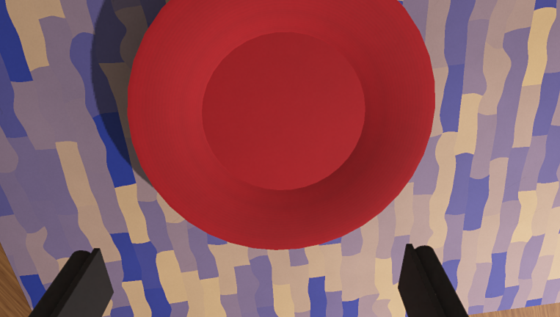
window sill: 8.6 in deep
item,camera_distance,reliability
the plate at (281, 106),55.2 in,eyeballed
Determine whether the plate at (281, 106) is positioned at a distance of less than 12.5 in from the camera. Yes
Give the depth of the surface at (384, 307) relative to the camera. About 11.4 in from the camera.
